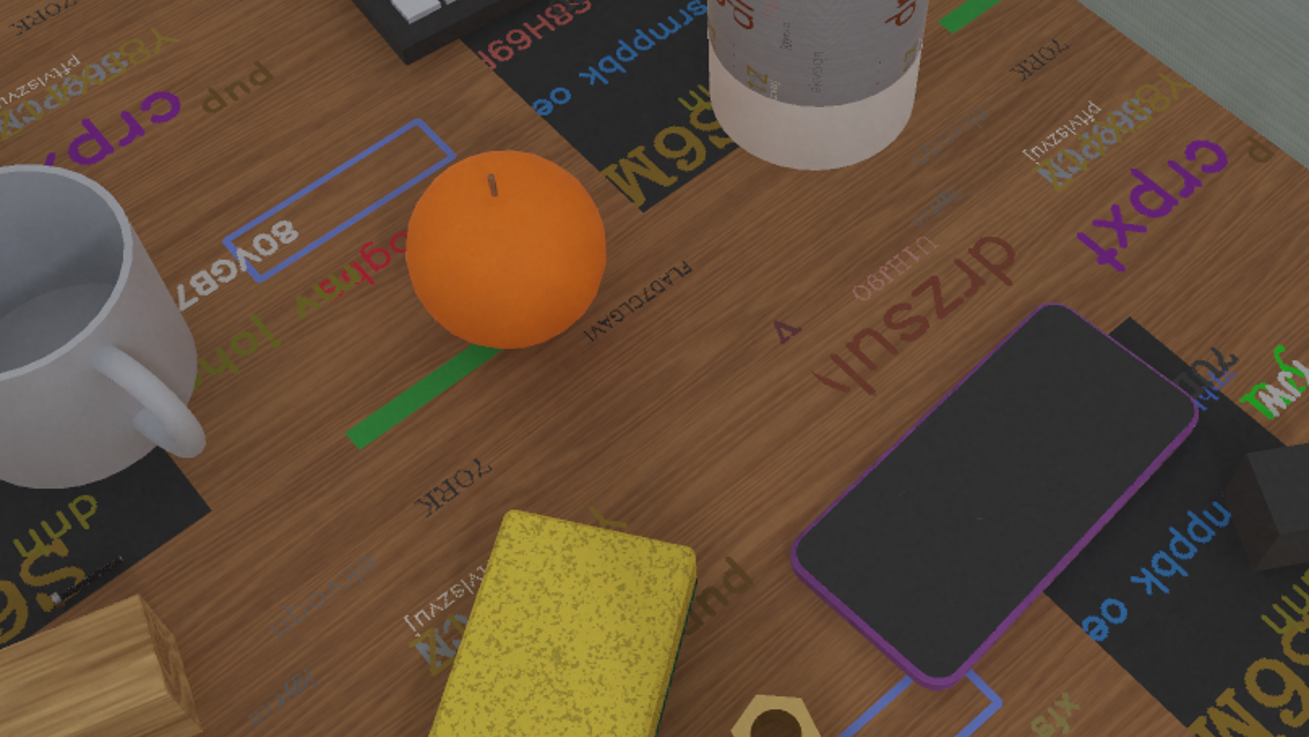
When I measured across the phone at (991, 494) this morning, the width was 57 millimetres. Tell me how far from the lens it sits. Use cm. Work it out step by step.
True span ≈ 5.7 cm (given)
Endpoints: (921, 419), (1070, 559)
Span in the image = √((1070 − 921)² + (559 − 419)²) = 204 px
Focal length ≈ 1550 px
Distance = focal length × true span ÷ span in the image = 1550 × 5.7 ÷ 204 = 43.3 cm
